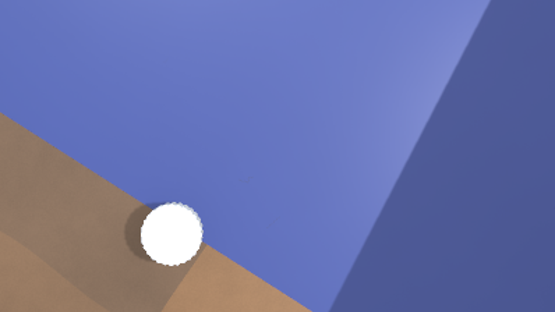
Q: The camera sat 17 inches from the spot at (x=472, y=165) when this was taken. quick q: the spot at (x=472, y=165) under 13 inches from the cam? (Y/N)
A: N.
